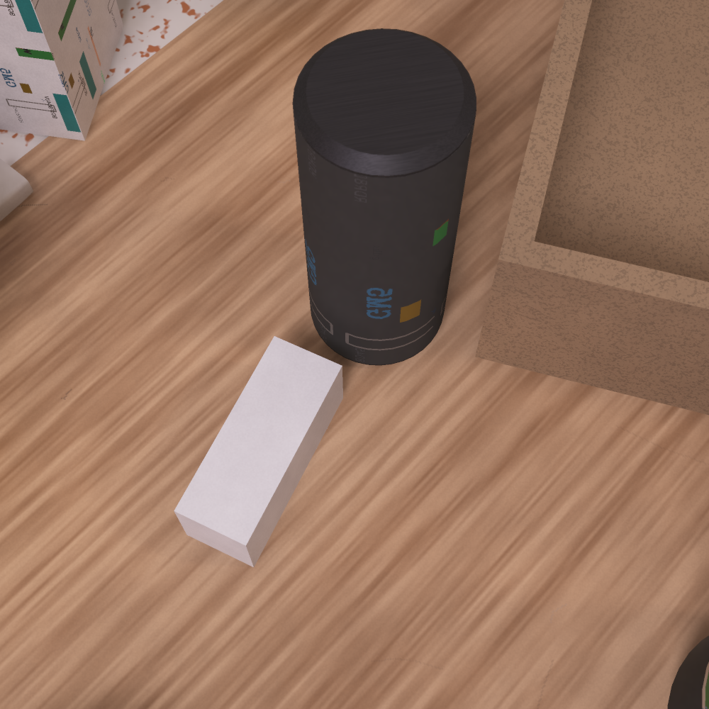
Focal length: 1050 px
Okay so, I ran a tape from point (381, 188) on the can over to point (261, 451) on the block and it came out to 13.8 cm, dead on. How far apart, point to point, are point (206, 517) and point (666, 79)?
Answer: 34.8 cm
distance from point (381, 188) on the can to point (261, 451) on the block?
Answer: It's 13.8 cm, as stated.
